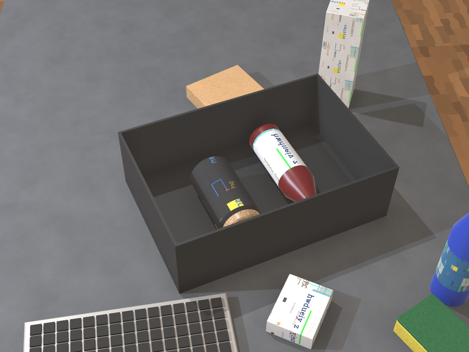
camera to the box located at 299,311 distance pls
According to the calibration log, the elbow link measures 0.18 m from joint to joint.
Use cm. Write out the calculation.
Actual size ≈ 7.2 cm
Opposite edges: (276, 301), (322, 320)
Size in the image = √((322 - 276)² + (320 - 301)²) = 50 px
Focal length ≈ 670 px
Distance from the camera = focal length · actual size / size in the image = 670 · 7.2 / 50 = 96.5 cm
